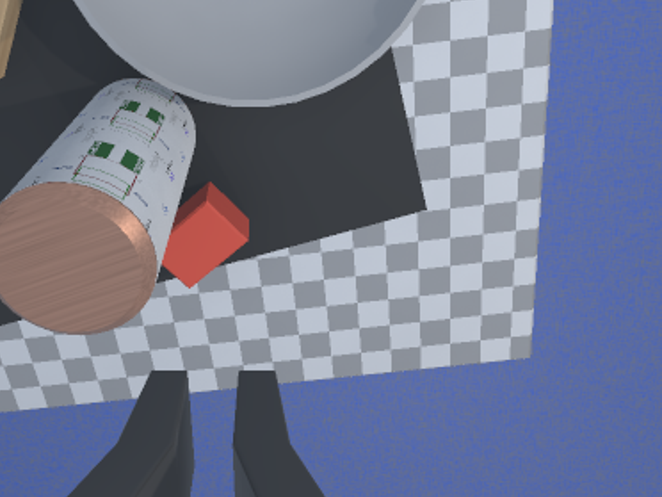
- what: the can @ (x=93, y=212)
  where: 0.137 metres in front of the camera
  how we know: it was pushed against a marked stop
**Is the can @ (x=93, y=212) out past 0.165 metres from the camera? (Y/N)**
N.

